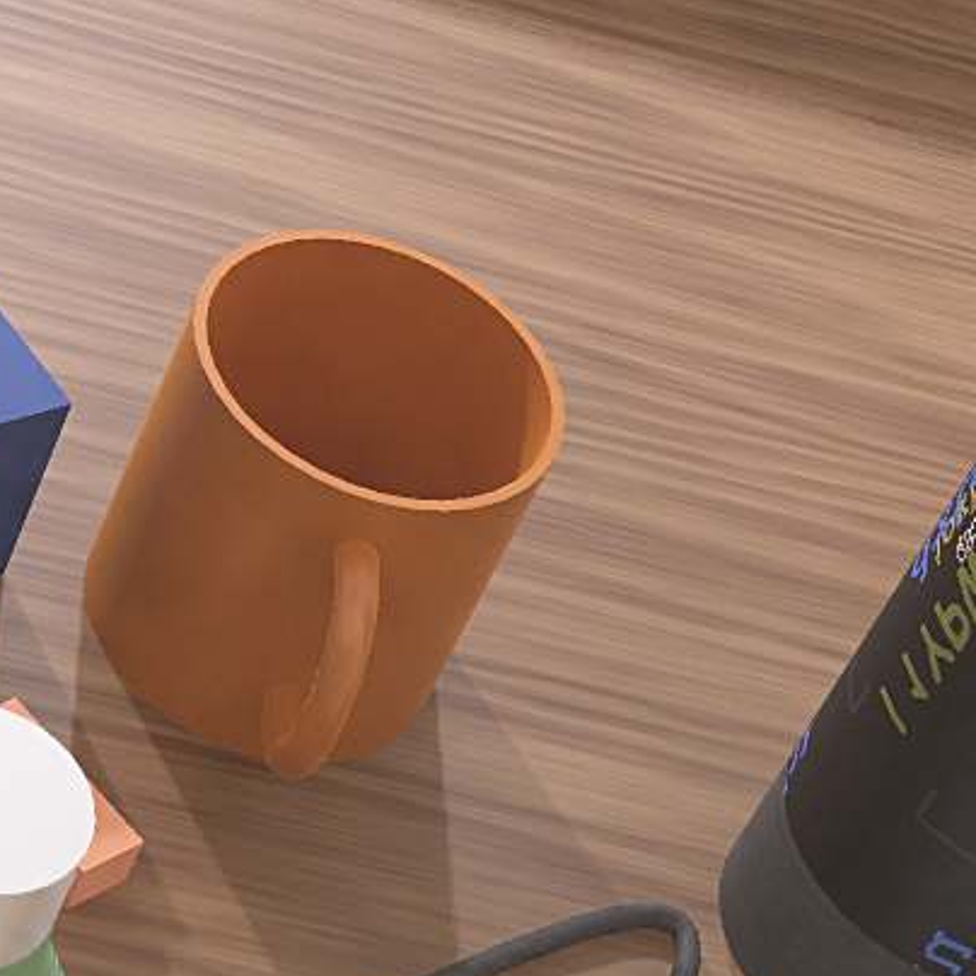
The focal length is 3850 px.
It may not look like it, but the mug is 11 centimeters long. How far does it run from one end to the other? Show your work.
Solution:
Physical size ~ 11.0 cm (from the question)
There's nothing to calculate: the length is 11.0 cm.
